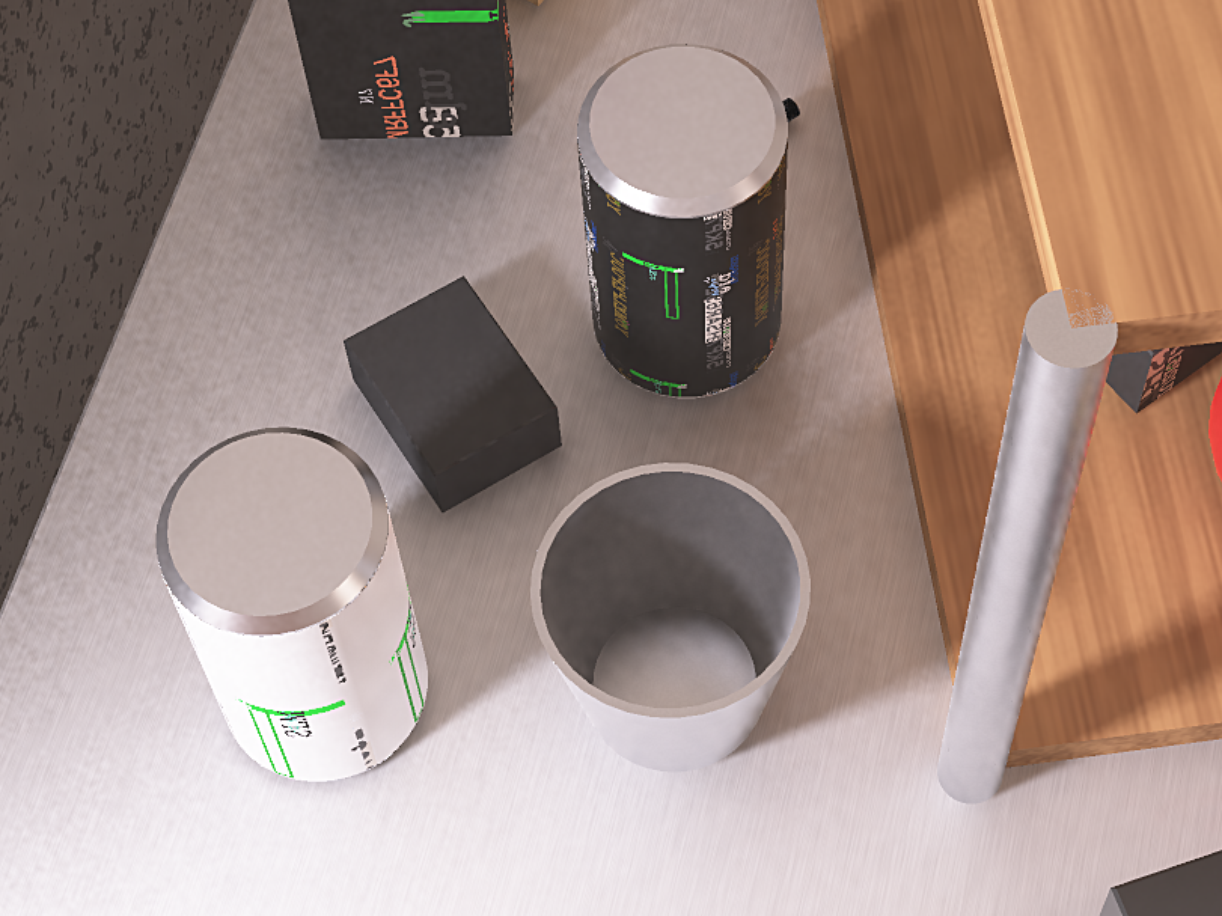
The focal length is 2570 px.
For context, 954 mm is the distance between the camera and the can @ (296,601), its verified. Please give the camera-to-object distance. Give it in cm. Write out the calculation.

Distance from the camera: about 95.4 cm (your figure)
So the depth is 95.4 cm.
